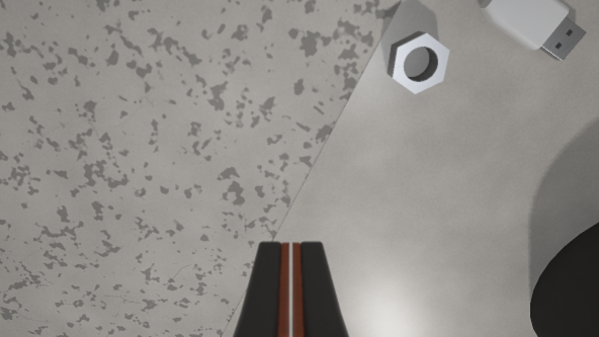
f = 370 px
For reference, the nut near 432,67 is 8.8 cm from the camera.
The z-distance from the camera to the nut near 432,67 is 8.8 cm.
